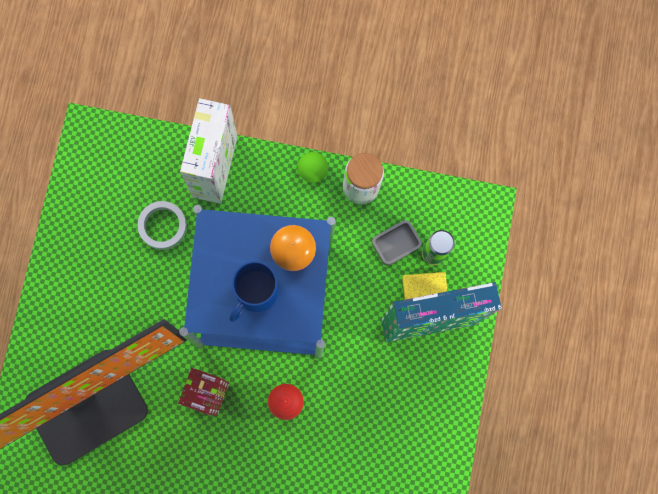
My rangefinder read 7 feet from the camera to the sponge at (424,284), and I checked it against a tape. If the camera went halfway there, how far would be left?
3.5 feet
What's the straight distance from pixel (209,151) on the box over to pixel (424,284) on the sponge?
1.8 feet
